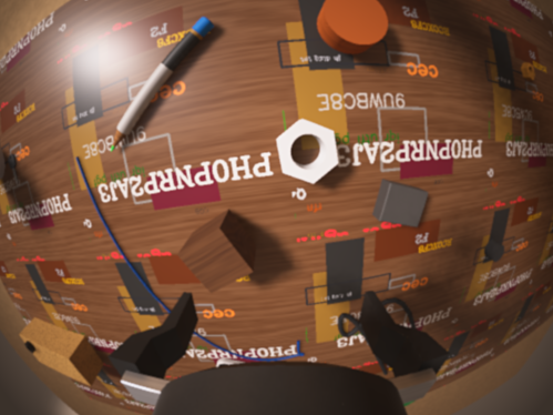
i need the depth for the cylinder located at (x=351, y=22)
4.9 inches

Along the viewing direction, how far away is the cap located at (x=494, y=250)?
7.7 inches

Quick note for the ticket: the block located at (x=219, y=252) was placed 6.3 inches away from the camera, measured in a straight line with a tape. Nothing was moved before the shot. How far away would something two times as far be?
12.6 inches

